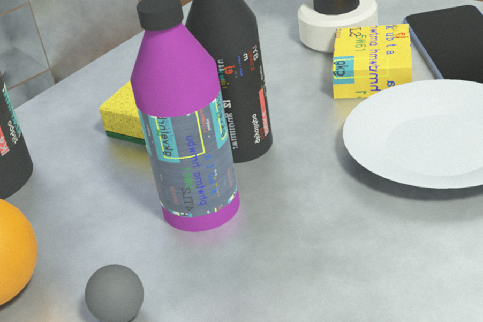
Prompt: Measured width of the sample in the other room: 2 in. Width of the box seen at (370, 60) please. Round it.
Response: roughly 3 in

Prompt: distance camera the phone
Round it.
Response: roughly 28 in

